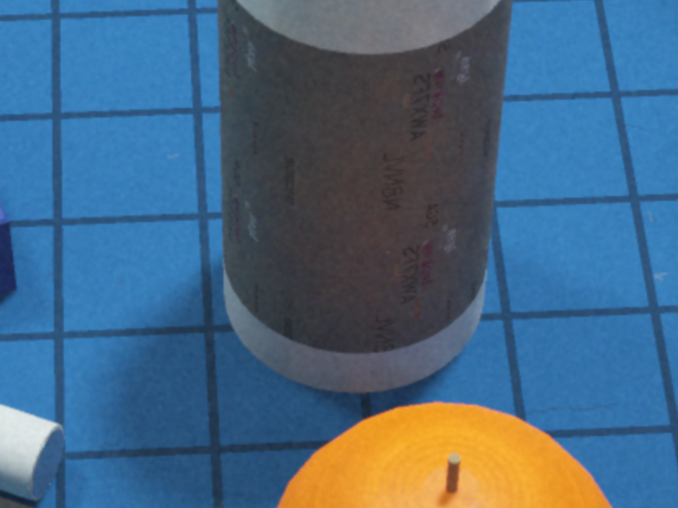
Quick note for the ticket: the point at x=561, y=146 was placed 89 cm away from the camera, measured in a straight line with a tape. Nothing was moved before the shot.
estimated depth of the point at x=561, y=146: 89 cm
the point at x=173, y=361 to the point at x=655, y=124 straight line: 18.2 cm
